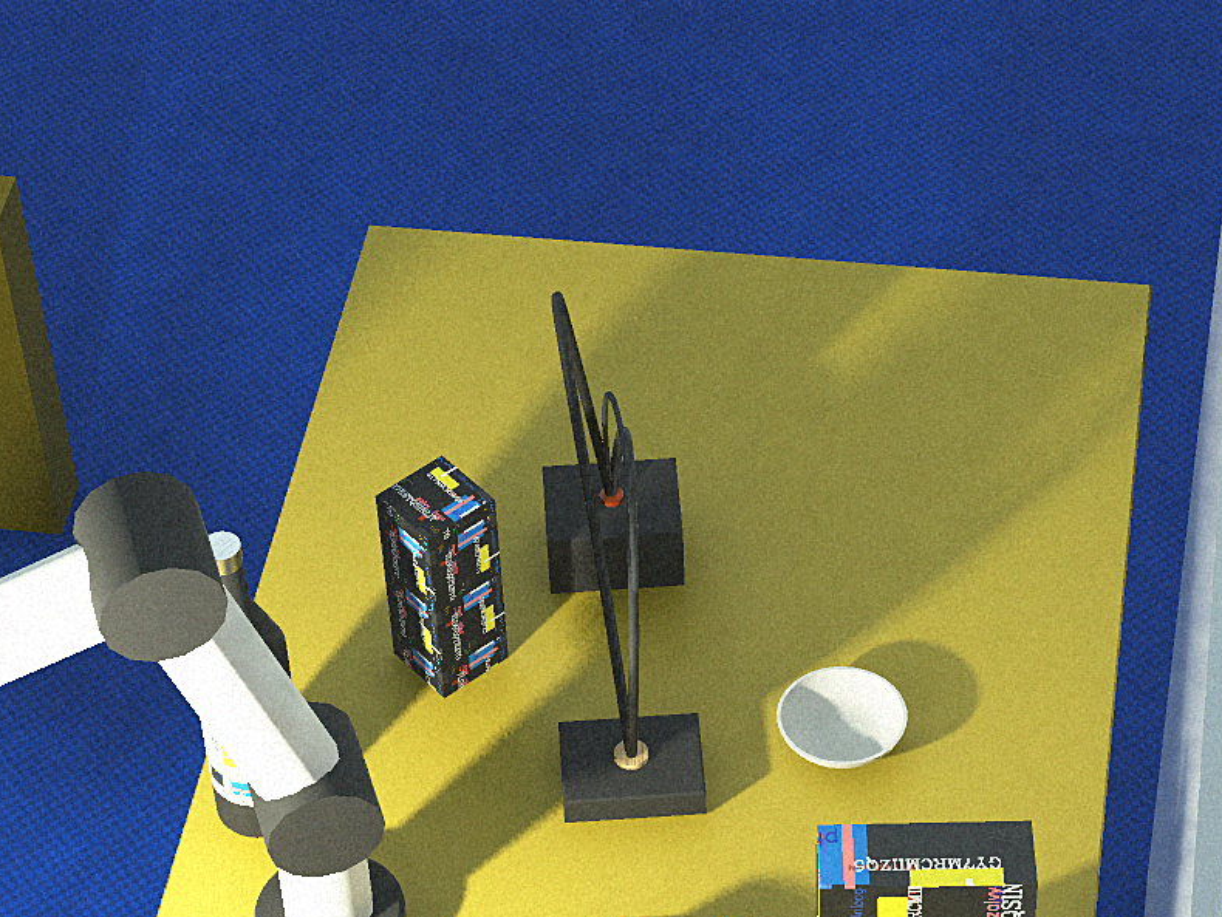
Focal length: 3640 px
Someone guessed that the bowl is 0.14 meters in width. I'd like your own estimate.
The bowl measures 0.11 meters across.
